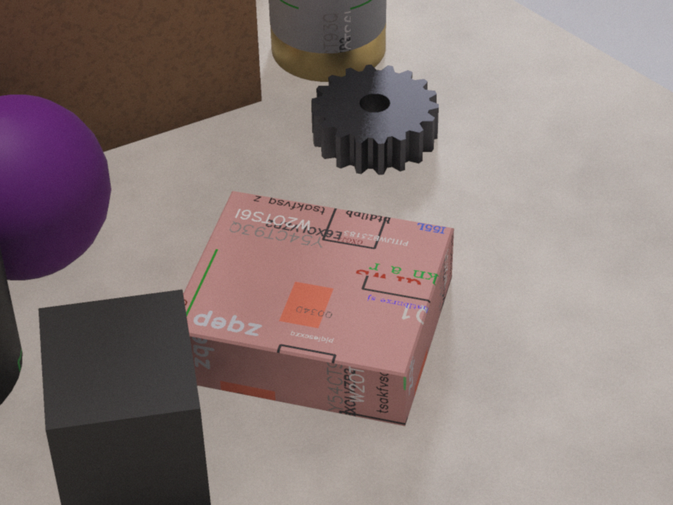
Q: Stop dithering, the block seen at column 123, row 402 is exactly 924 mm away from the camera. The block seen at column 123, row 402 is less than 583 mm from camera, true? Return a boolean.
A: false
